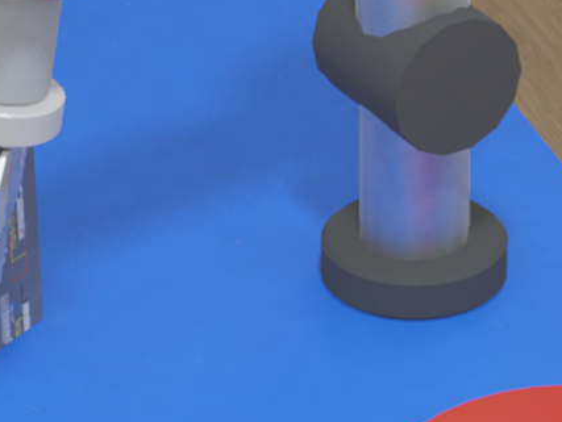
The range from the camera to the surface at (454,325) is 249 cm.
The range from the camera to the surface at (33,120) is 226 cm.
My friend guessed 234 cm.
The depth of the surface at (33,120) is 226 cm.
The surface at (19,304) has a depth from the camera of 247 cm.
